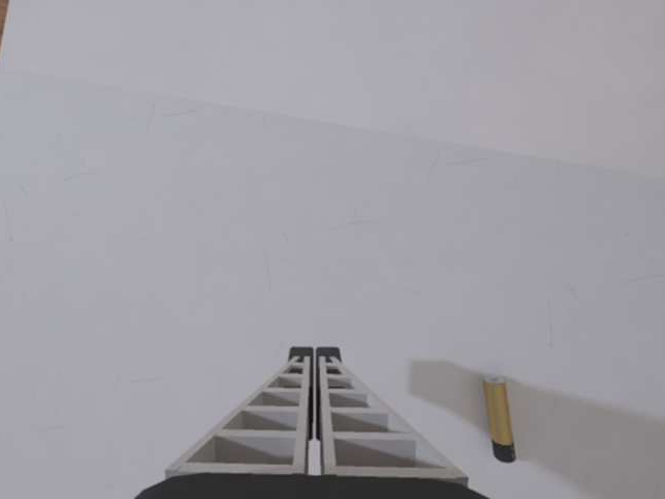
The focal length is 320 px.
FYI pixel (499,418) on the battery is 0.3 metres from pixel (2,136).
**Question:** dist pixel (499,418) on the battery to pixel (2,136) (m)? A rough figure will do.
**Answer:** 0.3

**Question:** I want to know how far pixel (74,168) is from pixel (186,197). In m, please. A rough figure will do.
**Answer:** 0.06

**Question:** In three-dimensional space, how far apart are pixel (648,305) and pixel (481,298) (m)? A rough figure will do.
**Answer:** 0.08

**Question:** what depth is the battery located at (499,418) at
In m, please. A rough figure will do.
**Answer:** 0.17

